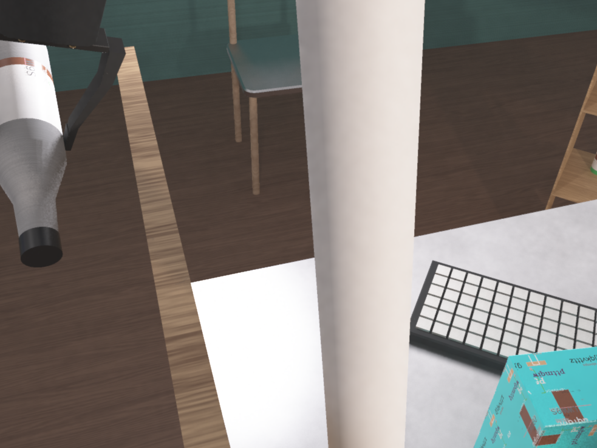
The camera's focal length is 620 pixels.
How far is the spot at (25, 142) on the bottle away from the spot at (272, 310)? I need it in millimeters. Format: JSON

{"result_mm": 375}

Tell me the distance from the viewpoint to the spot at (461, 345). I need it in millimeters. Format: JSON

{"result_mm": 708}

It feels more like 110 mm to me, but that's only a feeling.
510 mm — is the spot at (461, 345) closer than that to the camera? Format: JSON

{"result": false}

